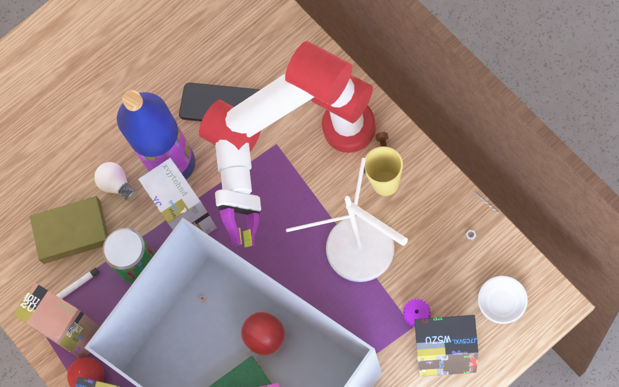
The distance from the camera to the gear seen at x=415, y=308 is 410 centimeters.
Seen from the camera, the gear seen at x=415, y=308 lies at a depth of 410 centimeters.
